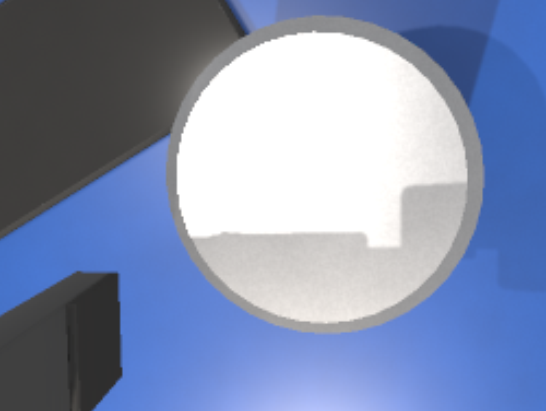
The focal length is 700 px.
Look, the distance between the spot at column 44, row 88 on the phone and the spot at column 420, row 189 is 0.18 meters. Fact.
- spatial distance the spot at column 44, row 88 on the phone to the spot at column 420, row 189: 0.18 meters
